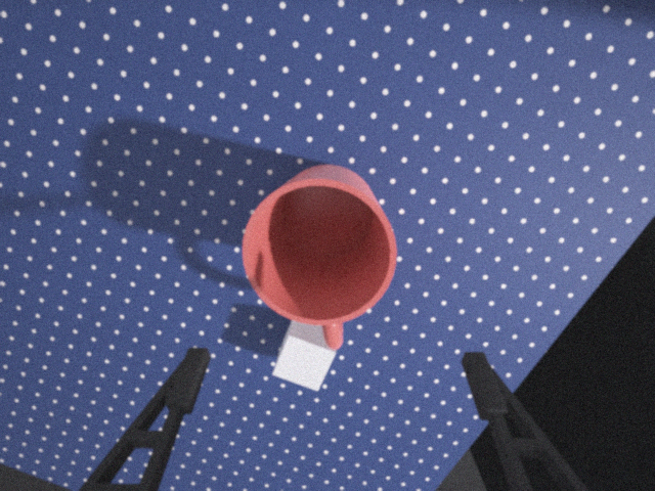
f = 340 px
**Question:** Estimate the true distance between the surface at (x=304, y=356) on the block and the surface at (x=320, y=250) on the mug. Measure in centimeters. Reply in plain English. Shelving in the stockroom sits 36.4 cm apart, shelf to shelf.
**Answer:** In the real scene, the surface at (x=304, y=356) on the block and the surface at (x=320, y=250) on the mug are separated by 8.2 centimetres, point to point.

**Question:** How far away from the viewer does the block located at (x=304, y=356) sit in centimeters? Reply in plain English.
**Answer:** Relative to the camera, the block located at (x=304, y=356) sits at a depth of 25.6 centimetres.

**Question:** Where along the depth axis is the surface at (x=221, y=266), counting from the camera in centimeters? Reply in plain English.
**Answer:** The camera is separated from the surface at (x=221, y=266) by 27.9 centimetres.

